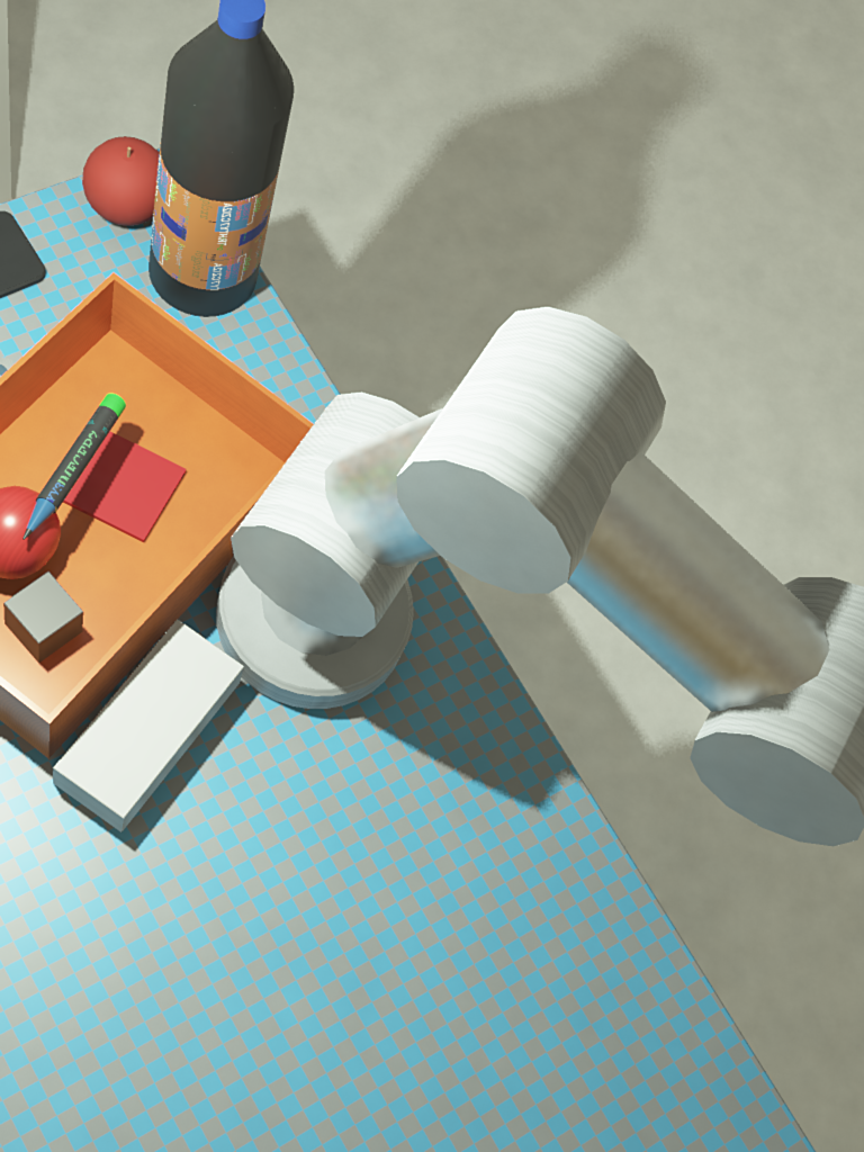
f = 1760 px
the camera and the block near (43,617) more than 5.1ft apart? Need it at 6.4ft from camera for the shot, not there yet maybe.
No
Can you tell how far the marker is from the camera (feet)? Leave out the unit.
4.1
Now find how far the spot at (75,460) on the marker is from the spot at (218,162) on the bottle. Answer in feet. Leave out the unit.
0.8
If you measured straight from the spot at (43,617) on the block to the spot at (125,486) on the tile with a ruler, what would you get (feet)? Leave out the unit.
0.5
